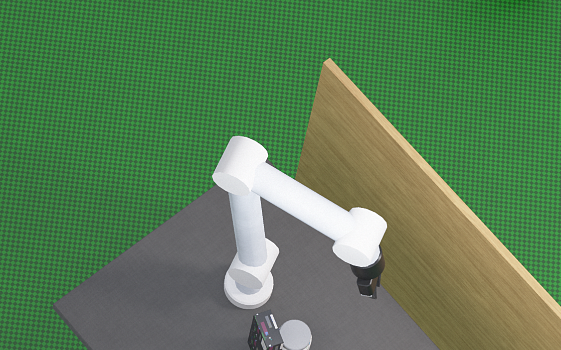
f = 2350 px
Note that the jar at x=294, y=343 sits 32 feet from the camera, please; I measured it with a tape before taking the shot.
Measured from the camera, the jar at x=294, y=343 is 32 feet away.
